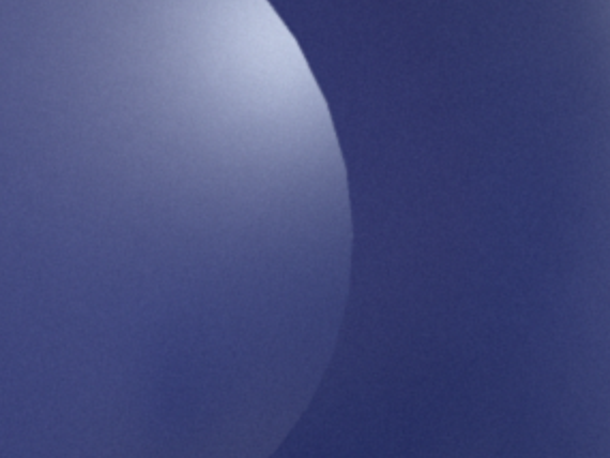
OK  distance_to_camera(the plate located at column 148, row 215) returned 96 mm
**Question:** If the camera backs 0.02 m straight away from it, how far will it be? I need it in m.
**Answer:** Going by the figure you gave, it's 0.116 m.

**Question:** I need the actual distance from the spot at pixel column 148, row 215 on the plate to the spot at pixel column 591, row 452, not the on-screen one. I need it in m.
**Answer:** It comes to 0.056 m.

